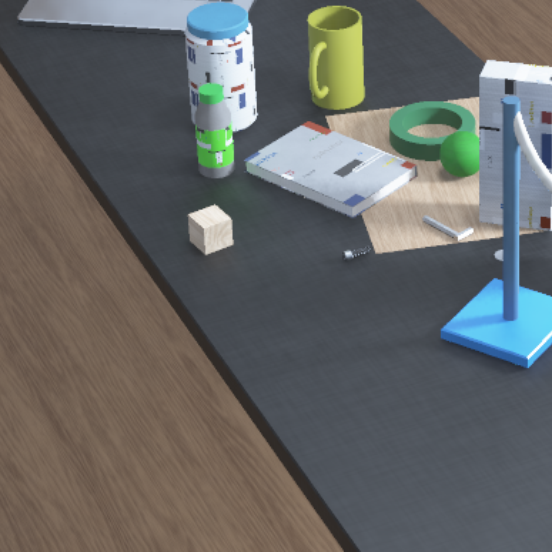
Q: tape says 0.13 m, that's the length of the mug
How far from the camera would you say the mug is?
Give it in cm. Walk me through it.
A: True size ≈ 13.0 cm (given)
Edge pixels: (334, 6), (337, 108)
Size in the image = √((337 − 334)² + (108 − 6)²) = 102 px
Focal length ≈ 2320 px
Distance = focal length × true size / size in the image = 2320 × 13.0 / 102 = 295.7 cm
